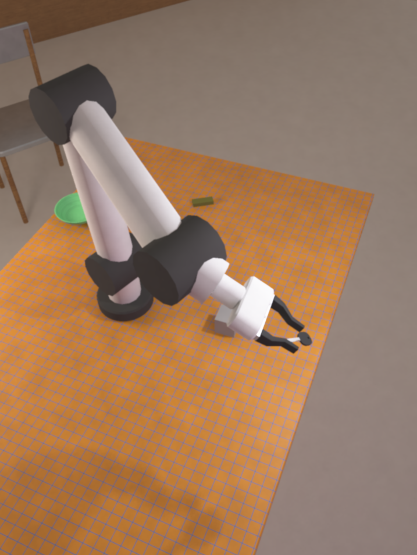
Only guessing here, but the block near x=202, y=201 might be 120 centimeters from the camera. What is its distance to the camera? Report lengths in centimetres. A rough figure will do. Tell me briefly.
The block near x=202, y=201 sits 155 centimeters from the camera.
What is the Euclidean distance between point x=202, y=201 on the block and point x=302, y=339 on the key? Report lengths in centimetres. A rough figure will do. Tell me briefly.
Going straight from point x=202, y=201 on the block to point x=302, y=339 on the key covers 77 centimeters.
